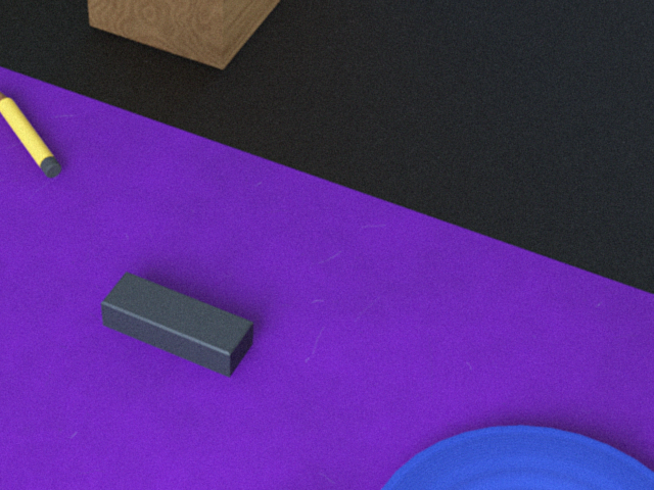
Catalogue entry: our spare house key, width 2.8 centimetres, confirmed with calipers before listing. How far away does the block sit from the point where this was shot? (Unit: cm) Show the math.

True size ≈ 4.2 cm
Edges: (166, 351), (187, 296)
Size in the image = √((187 − 166)² + (351 − 296)²) = 59 px
Focal length ≈ 1490 px
Distance = focal length × true size ÷ size in the image = 1490 × 4.2 ÷ 59 = 106.1 cm
